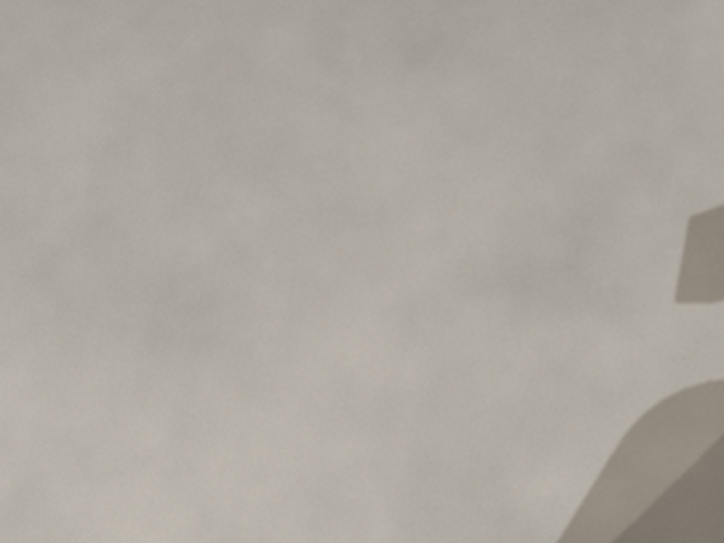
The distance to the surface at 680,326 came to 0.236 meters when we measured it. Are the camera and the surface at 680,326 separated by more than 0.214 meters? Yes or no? yes
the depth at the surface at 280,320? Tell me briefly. The camera is 0.255 meters from the surface at 280,320.
